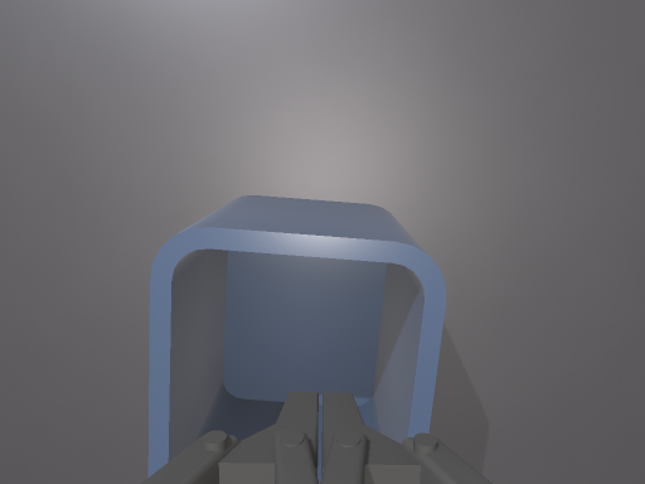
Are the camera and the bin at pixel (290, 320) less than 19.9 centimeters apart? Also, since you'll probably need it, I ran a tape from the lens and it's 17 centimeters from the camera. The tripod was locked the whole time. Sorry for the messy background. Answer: Yes
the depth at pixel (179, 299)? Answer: 11.1 centimeters
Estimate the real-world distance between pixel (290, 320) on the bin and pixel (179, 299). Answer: 6.4 centimeters
